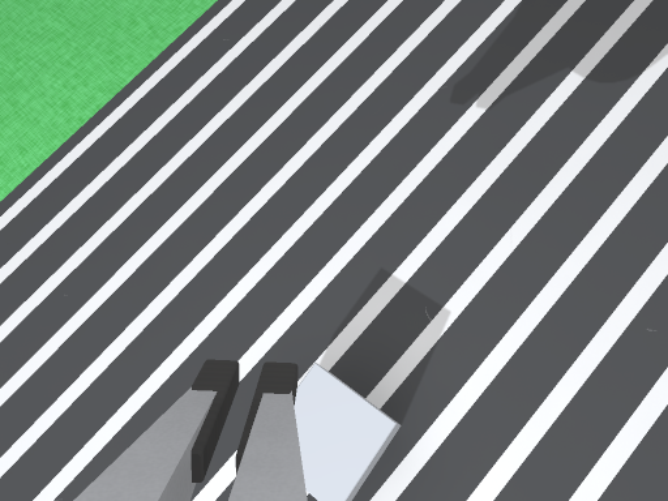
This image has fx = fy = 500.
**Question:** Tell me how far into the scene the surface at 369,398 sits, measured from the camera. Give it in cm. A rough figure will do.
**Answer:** ~24 centimeters.

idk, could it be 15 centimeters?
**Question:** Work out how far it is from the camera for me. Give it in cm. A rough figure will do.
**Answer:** ~24 centimeters.

